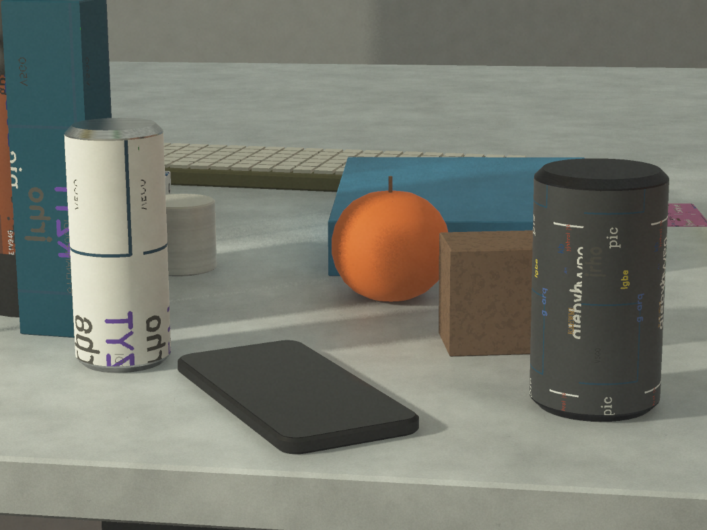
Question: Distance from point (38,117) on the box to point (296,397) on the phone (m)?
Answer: 0.239

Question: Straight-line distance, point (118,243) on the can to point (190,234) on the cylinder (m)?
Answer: 0.226

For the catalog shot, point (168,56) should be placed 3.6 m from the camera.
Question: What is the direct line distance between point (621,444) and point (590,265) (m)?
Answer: 0.087

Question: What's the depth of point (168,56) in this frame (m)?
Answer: 3.618

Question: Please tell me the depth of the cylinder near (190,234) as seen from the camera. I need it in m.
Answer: 1.067

